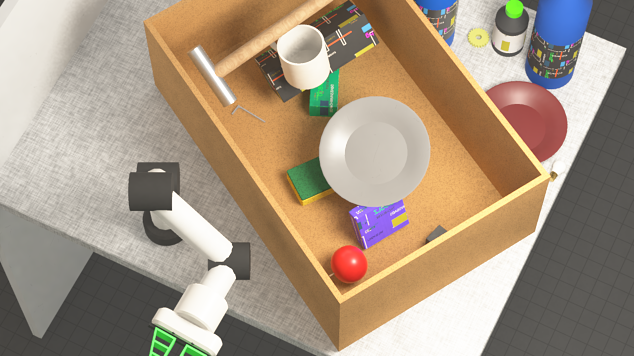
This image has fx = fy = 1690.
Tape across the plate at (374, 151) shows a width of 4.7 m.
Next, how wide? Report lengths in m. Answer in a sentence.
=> I think there's been a mix-up: it looks like 0.19 m, not 4.7 m.
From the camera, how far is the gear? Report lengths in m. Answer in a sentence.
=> It's 3.04 m away.
